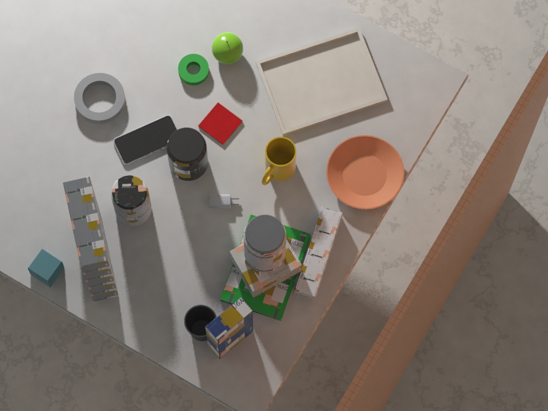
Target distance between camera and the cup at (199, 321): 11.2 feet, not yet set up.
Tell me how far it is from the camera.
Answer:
about 13.4 feet
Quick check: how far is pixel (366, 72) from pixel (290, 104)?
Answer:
about 0.6 feet
